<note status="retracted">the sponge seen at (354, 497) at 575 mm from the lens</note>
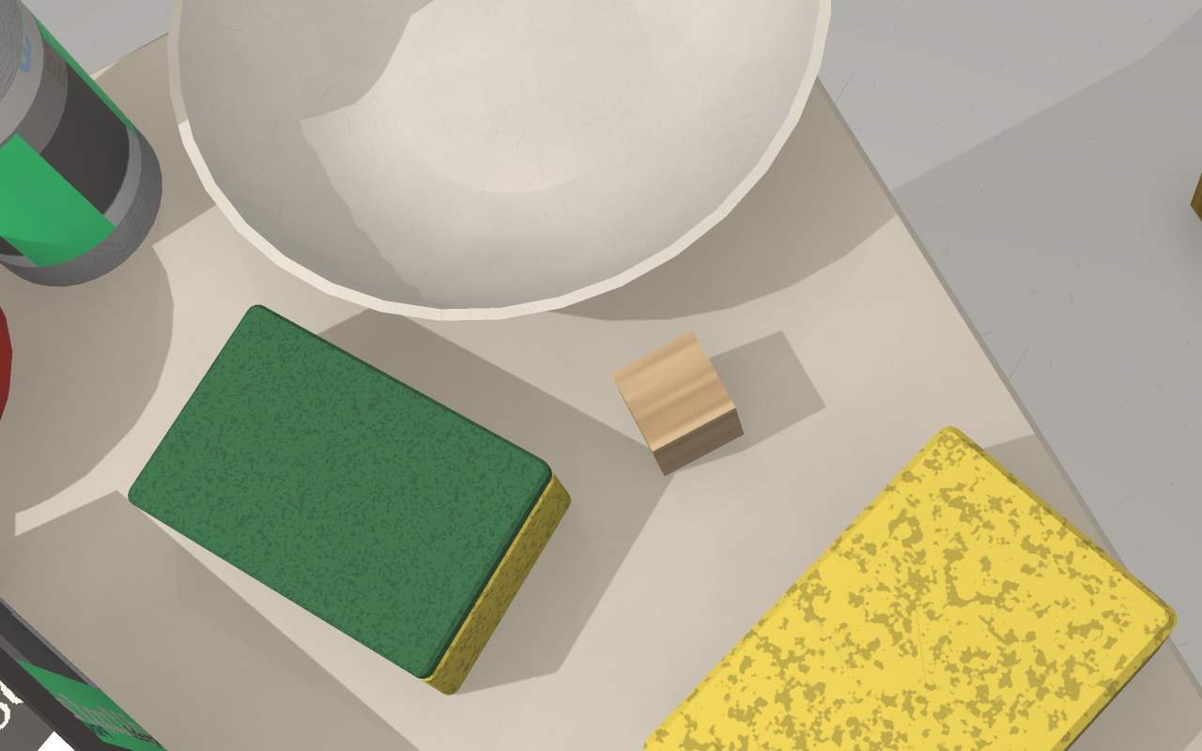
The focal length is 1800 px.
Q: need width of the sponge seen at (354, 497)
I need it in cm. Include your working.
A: Depth ≈ 43.7 cm
Edges: (288, 598), (415, 389)
Span in the image = √((415 − 288)² + (598 − 389)²) = 245 px
Actual span = depth × span in the image / focal length = 43.7 × 245 / 1800 = 5.9 cm
